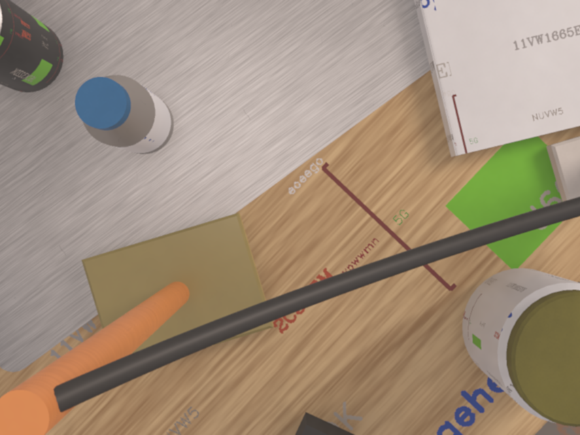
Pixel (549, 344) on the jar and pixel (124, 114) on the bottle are 283 millimetres apart.
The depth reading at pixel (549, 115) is 583 millimetres.
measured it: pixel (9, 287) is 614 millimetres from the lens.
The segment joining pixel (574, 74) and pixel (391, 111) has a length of 134 millimetres.
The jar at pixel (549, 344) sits 480 millimetres from the camera.
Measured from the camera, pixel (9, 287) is 614 millimetres away.
